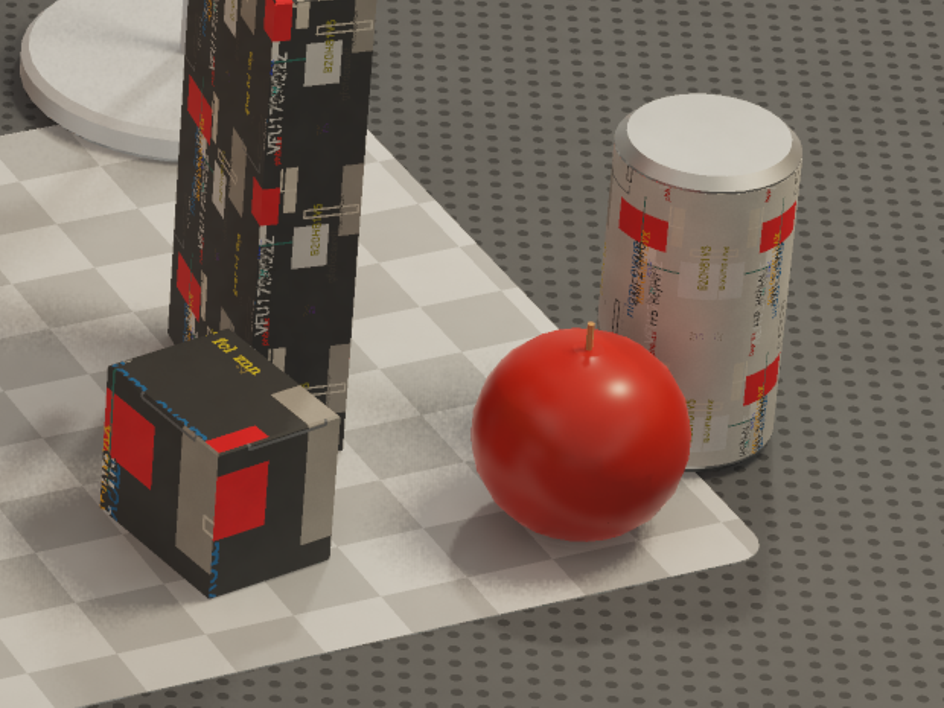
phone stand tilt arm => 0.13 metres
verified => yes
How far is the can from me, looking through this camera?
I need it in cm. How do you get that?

Actual span ≈ 10.6 cm
Edges: (683, 394), (713, 94)
Apparent span = sqrt((713 - 683)^2 + (394 - 94)^2) = 301 px
Focal length ≈ 7680 px
Depth = focal length * actual span / apparent span = 7680 * 10.6 / 301 = 270.5 cm
